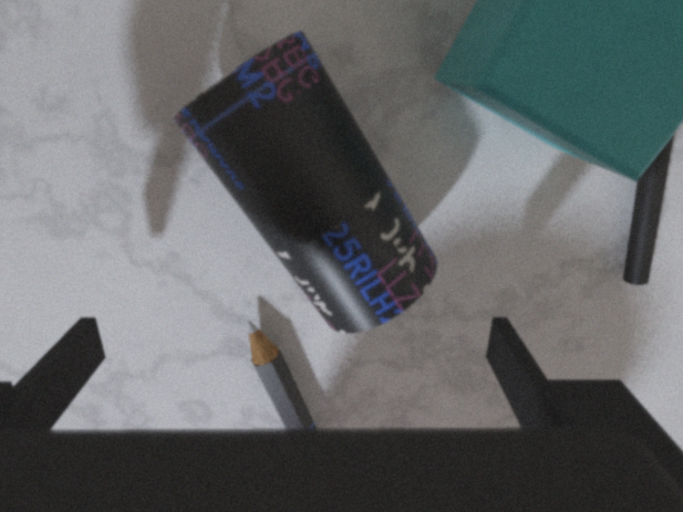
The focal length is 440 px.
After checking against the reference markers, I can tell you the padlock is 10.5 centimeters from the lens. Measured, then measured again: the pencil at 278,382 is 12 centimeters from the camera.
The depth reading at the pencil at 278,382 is 12 centimeters.
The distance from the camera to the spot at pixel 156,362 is 12.7 centimeters.
